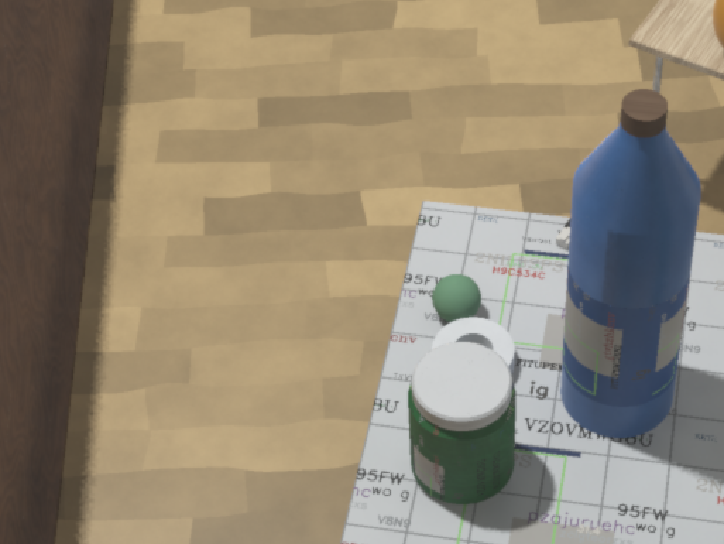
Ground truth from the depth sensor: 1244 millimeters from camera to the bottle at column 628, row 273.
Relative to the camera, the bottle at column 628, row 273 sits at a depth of 1244 millimeters.
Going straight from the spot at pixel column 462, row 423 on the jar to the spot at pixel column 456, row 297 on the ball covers 187 millimeters.
